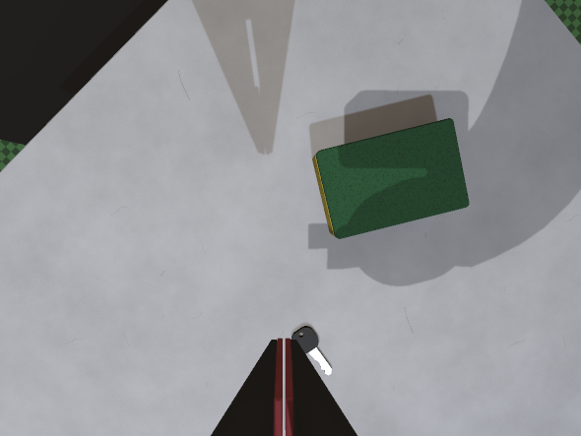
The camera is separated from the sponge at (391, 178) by 0.201 m.
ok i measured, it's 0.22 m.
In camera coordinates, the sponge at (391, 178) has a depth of 0.22 m.
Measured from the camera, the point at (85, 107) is 0.238 m away.
